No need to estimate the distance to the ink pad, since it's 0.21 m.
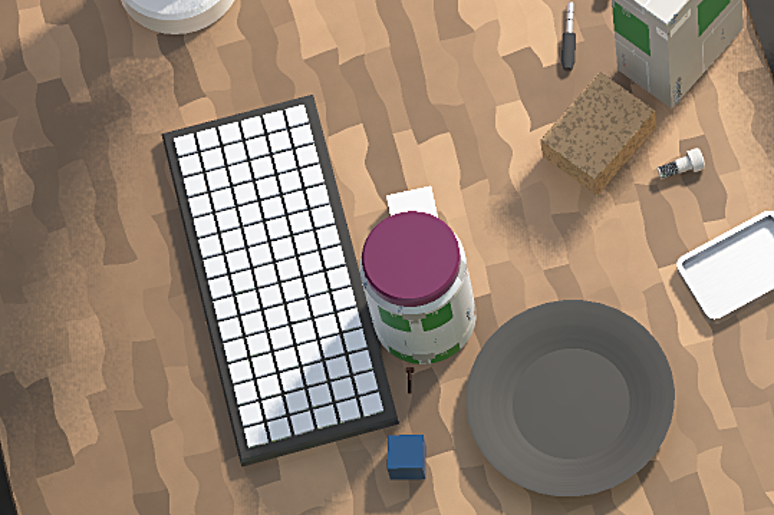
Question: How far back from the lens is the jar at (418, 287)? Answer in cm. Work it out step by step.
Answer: Real size ≈ 8.2 cm
Edge pixels: (366, 297), (469, 277)
Size in the image = √((469 − 366)² + (297 − 277)²) = 105 px
Focal length ≈ 3620 px
Depth = focal length × real size / size in the image = 3620 × 8.2 / 105 = 282.7 cm
